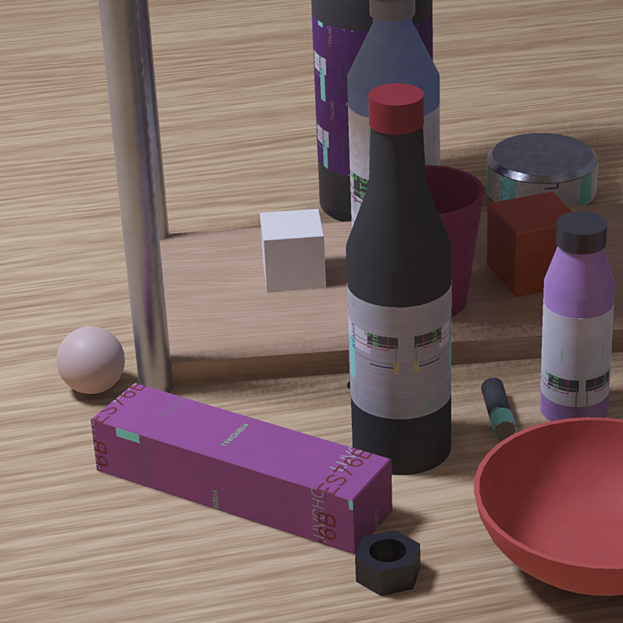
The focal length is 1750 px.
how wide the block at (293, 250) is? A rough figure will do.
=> 4 centimetres
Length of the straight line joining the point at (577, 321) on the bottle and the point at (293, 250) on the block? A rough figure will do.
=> 23 centimetres
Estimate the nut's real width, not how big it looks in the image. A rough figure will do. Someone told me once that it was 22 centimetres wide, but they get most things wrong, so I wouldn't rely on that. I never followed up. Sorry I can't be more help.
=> 3 centimetres
